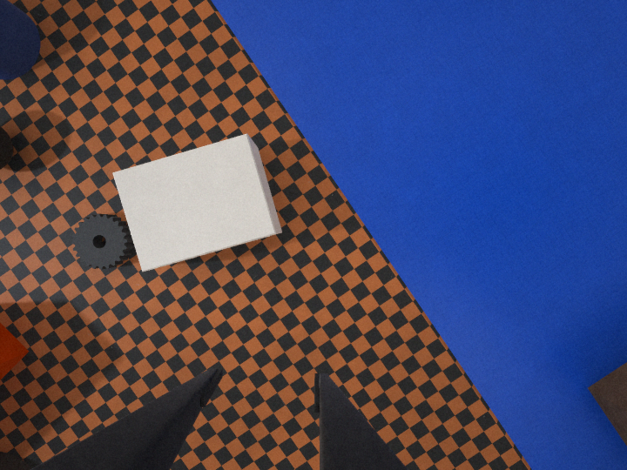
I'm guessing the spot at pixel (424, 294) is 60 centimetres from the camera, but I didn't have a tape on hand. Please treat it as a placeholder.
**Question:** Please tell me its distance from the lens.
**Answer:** About 97.4 centimetres

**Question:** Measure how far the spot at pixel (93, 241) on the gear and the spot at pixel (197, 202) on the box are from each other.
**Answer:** About 9.9 centimetres

